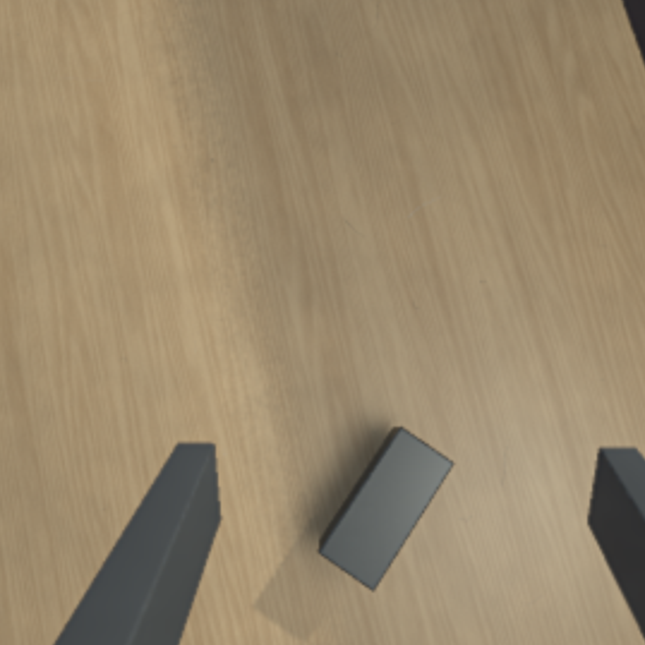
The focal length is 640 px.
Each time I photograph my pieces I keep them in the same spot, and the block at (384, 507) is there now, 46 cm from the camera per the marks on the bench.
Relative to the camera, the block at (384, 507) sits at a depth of 46 cm.
